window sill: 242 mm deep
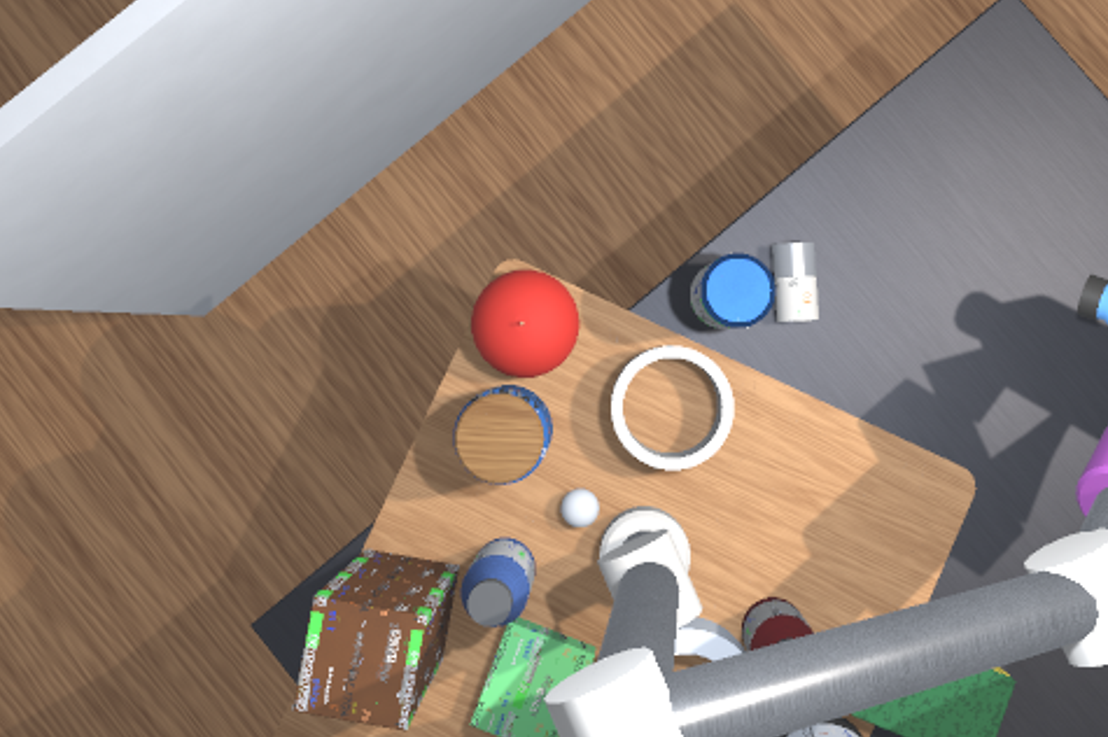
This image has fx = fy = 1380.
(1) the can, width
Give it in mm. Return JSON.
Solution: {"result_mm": 57}
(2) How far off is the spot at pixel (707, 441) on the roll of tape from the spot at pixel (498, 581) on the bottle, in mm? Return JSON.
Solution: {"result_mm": 200}
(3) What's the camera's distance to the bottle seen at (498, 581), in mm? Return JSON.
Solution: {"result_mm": 952}
